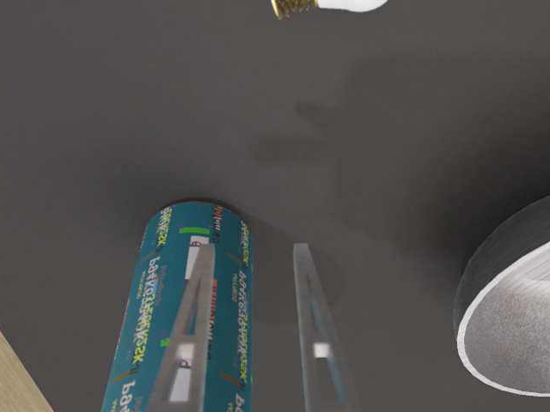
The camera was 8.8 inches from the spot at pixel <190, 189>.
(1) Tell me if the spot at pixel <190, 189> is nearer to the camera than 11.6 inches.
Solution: Yes.
